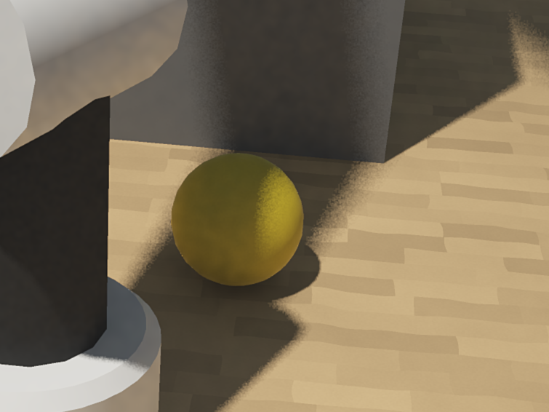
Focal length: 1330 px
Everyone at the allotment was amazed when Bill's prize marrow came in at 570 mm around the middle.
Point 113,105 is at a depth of 514 mm.
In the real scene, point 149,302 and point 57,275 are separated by 105 mm, point to point.
